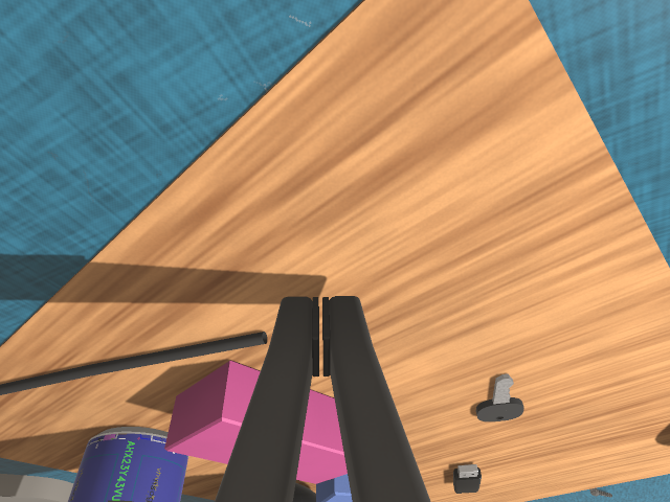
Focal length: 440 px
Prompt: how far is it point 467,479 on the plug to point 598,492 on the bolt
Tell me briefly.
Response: Just about 13.6 cm.

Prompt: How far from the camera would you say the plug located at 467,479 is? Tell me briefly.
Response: That's 29.4 cm.

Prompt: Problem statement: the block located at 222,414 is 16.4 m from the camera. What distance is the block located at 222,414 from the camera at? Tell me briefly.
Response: That 16.4 m doesn't fit this picture. I'd estimate 16.4 cm.

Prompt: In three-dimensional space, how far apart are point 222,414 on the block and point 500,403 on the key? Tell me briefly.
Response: ~13.2 cm

